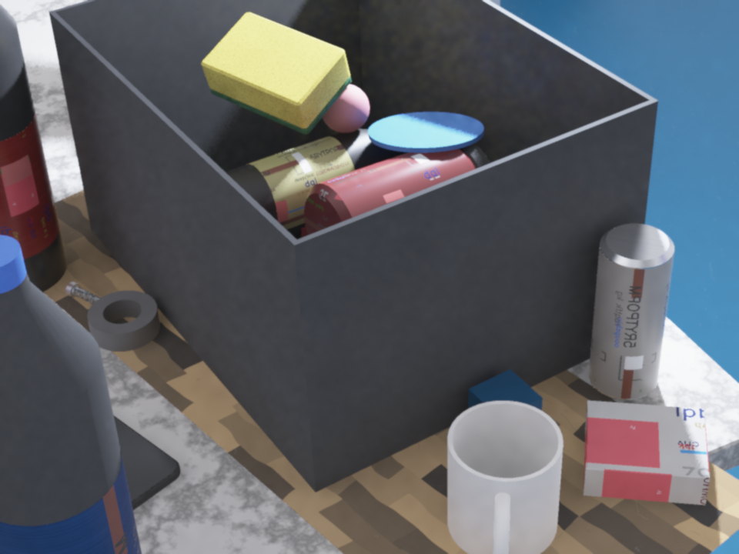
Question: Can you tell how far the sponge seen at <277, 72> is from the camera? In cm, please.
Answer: Roughly 106.9 centimetres

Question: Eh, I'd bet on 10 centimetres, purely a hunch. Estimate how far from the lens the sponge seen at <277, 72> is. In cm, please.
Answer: Roughly 106.9 centimetres

